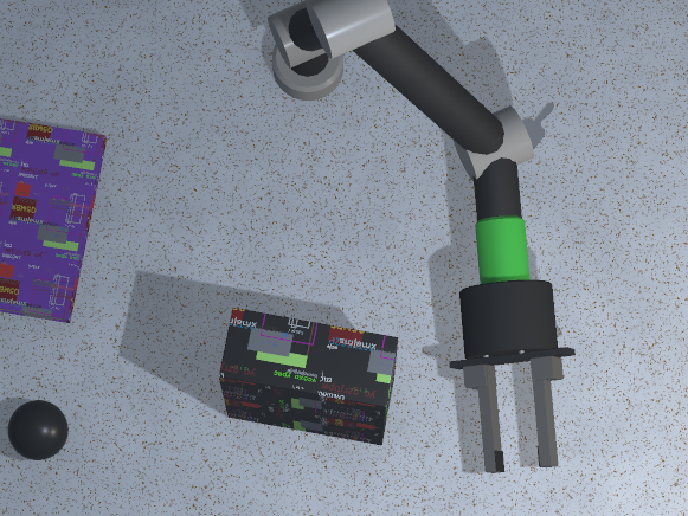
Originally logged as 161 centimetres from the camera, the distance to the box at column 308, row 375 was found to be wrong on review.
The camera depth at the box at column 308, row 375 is 221 centimetres.
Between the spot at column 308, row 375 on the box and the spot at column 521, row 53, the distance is 46 centimetres.
